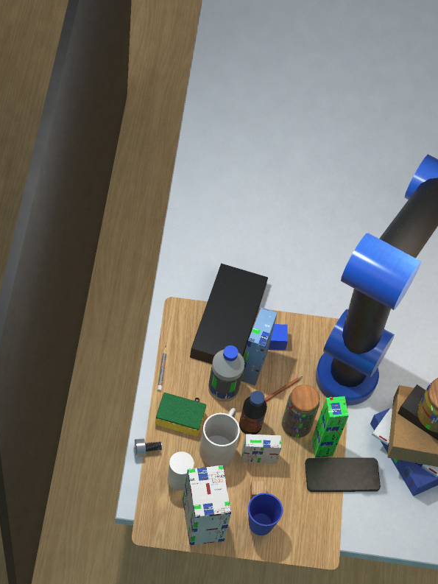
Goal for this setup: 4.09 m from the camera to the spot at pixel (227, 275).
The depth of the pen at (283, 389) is 2.91 m.
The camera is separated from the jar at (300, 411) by 2.75 m.
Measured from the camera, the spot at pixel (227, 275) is 3 m away.
